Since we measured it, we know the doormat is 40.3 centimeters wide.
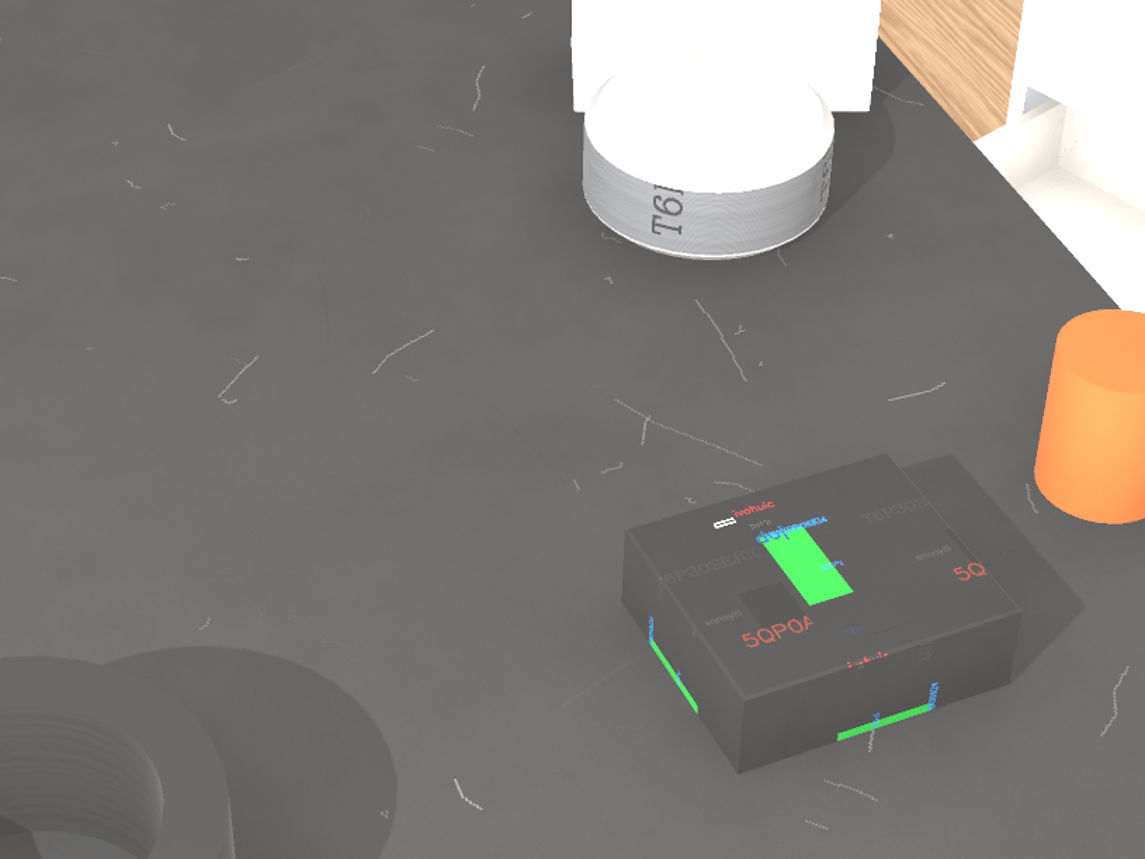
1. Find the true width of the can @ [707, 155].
8.3 centimeters.
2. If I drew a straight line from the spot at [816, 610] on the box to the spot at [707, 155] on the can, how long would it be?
21.1 centimeters.
